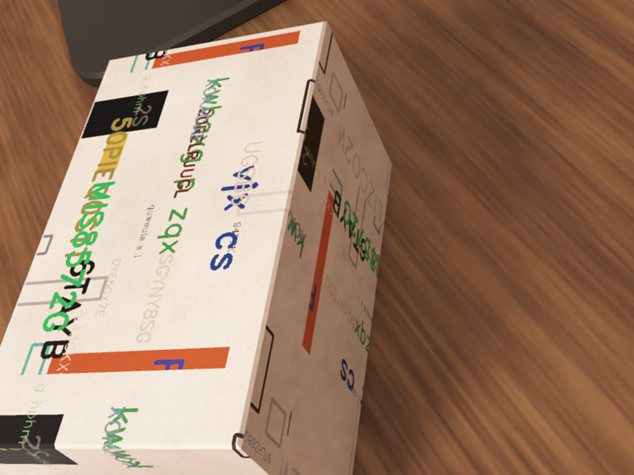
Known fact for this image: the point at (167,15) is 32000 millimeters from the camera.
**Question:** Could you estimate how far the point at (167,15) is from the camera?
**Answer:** That 32000 millimeters doesn't fit this picture. I'd estimate 391 millimeters.

